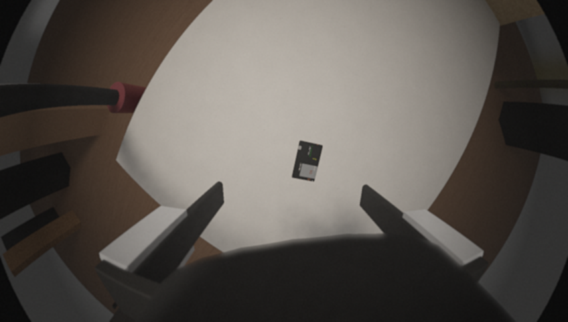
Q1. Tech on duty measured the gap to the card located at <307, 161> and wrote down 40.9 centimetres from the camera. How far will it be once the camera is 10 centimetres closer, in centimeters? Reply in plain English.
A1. Going by the figure you gave, it's 30.9 centimetres.

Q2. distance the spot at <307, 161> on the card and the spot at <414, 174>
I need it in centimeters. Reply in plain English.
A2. The distance from the spot at <307, 161> on the card to the spot at <414, 174> is 30.9 centimetres.

